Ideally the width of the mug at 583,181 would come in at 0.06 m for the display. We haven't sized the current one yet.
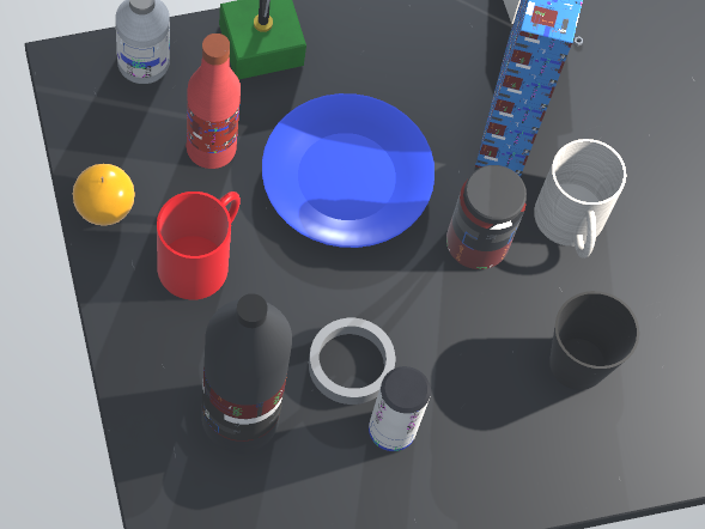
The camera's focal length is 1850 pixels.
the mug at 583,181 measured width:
0.08 m
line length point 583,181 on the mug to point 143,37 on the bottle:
0.54 m
